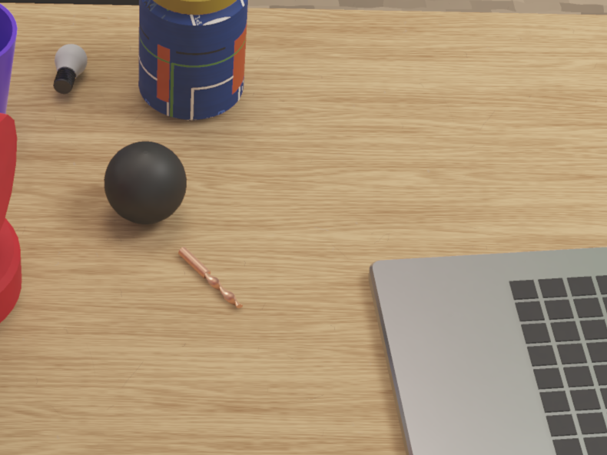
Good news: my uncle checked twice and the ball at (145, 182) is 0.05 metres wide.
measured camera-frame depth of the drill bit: 1.36 metres.
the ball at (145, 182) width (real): 0.05 metres.
